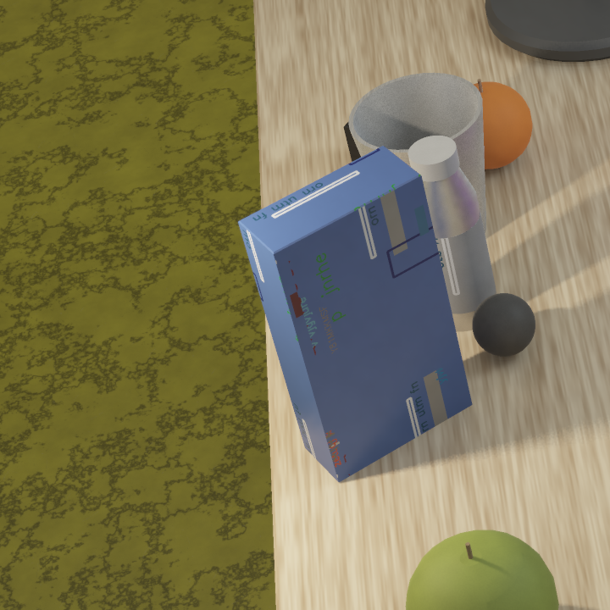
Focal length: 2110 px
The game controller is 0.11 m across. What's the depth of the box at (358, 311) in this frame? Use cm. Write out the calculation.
Actual size ≈ 10.6 cm
Opposite edges: (273, 340), (446, 288)
Apparent size = √((446 - 273)² + (340 - 288)²) = 181 px
Distance = focal length × actual size / apparent size = 2110 × 10.6 / 181 = 123.6 cm
